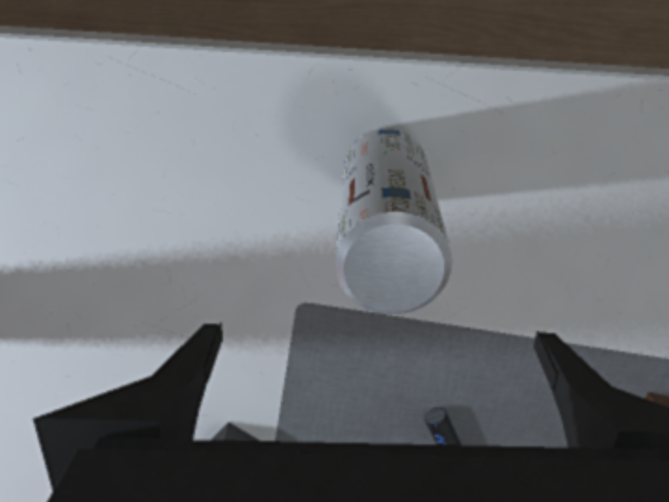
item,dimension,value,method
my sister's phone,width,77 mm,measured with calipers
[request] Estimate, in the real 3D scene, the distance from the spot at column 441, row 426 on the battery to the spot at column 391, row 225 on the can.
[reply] 257 mm
